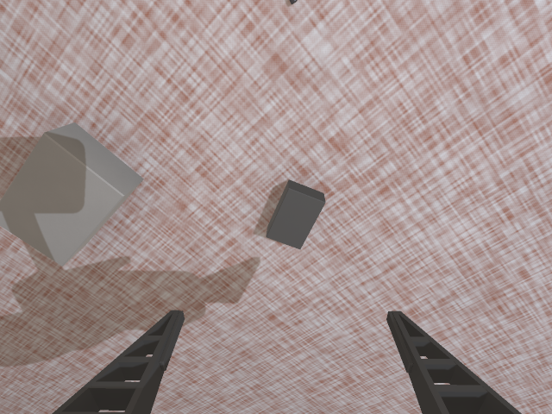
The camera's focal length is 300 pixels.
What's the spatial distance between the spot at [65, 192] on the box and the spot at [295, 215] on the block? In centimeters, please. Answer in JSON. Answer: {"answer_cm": 15}
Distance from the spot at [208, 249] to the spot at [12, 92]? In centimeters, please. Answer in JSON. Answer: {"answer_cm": 17}
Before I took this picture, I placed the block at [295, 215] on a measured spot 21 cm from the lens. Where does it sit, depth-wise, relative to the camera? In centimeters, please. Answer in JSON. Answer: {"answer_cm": 21}
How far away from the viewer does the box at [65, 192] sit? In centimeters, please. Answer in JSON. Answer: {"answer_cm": 20}
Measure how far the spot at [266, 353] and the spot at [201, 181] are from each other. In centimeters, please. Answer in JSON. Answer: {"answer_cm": 19}
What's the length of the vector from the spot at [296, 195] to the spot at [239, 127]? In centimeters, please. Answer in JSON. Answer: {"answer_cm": 6}
